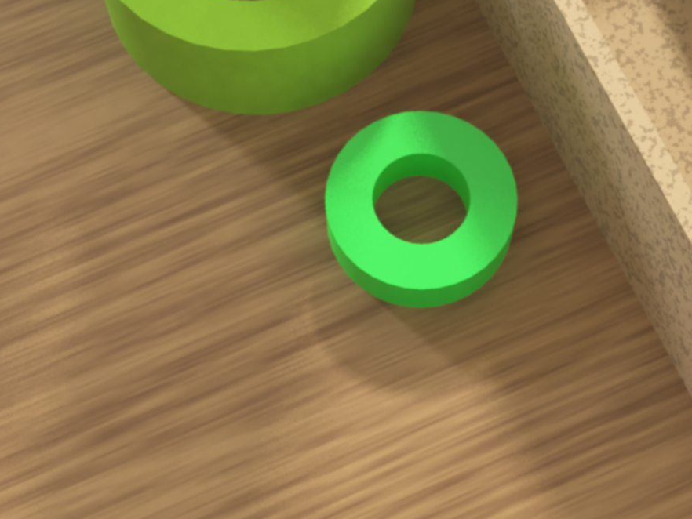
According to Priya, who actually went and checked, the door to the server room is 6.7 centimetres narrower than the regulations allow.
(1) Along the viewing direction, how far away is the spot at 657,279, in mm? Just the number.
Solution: 529
